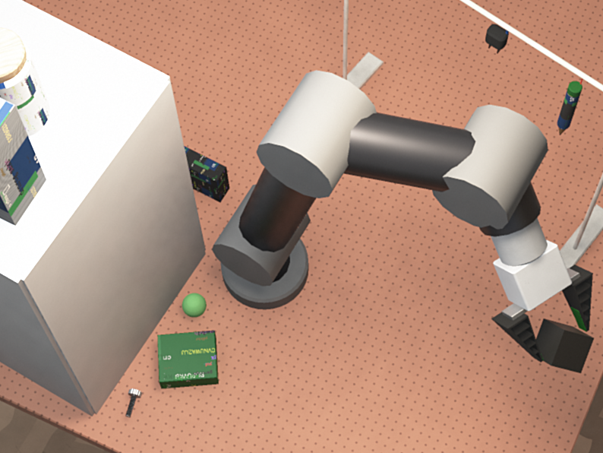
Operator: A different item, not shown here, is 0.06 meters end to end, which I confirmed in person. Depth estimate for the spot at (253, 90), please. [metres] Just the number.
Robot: 2.07
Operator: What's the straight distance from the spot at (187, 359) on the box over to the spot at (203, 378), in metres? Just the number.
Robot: 0.04
